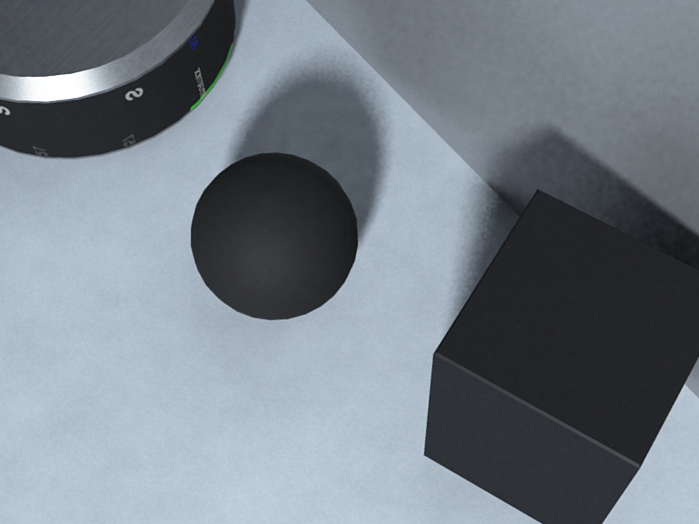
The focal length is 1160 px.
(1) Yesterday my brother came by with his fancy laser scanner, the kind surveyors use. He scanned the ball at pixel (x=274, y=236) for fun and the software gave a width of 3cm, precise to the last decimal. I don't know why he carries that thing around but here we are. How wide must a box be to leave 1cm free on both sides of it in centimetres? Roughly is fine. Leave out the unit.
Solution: 5
